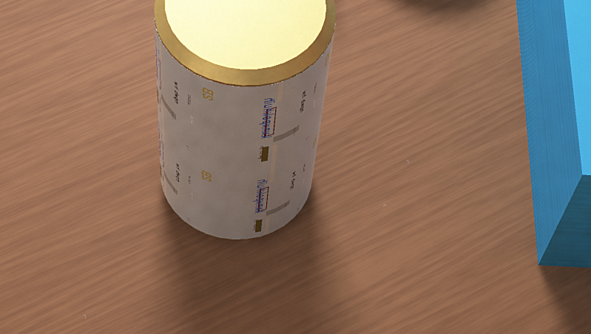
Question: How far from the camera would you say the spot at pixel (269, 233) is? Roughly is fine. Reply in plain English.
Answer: Relative to the camera, the spot at pixel (269, 233) sits at a depth of 55 centimetres.

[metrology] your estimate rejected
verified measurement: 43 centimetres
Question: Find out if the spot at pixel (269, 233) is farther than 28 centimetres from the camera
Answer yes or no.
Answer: Yes.

